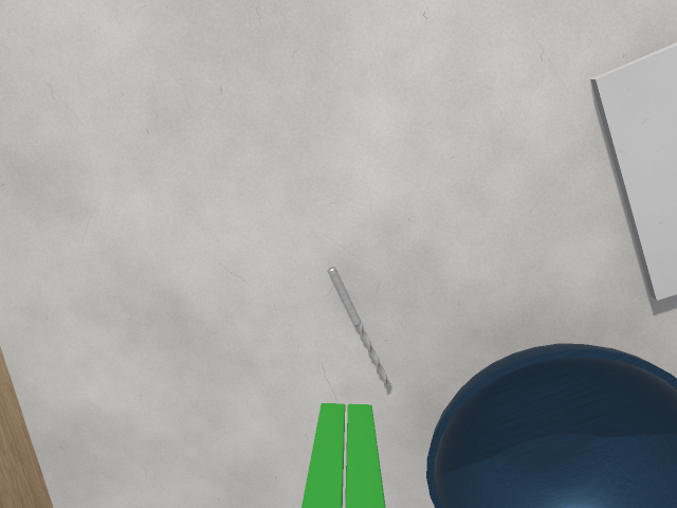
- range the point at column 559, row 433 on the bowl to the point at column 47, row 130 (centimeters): 24
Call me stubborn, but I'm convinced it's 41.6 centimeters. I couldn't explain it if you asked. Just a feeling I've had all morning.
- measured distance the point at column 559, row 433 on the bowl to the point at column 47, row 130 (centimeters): 24
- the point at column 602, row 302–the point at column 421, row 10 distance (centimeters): 13
